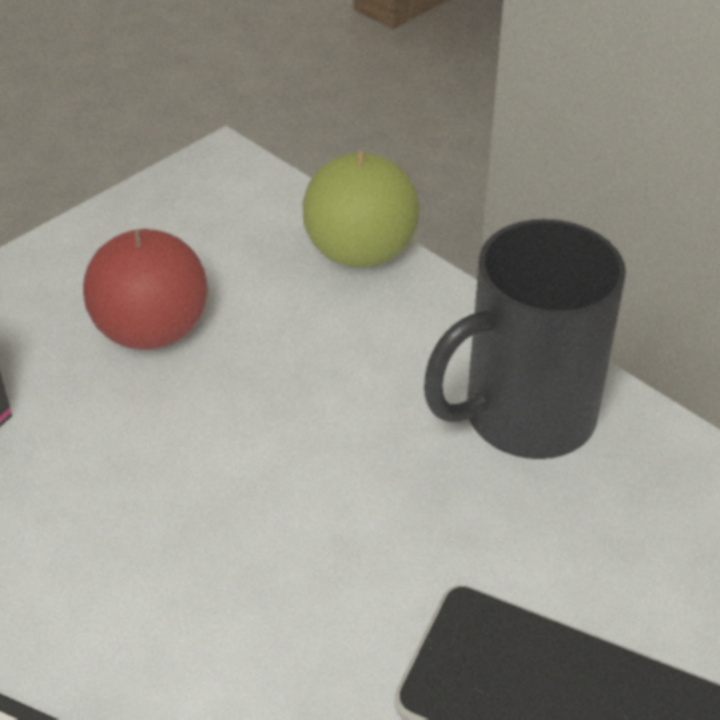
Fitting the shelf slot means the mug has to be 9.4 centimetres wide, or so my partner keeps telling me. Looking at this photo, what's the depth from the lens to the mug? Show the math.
True size ≈ 7.6 cm
Opposite edges: (475, 305), (607, 369)
Size in pixels = √((607 - 475)² + (369 - 305)²) = 147 px
Focal length ≈ 1240 px
Depth = focal length × true size / size in pixels = 1240 × 7.6 / 147 = 64.1 cm
